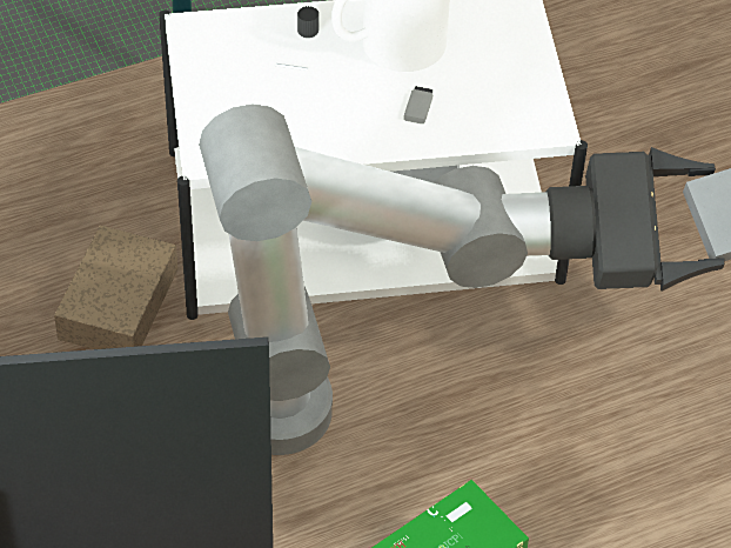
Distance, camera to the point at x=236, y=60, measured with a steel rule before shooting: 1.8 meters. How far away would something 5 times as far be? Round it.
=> That comes to 9 meters.
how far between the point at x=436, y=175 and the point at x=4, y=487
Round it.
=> It comes to 0.6 meters.
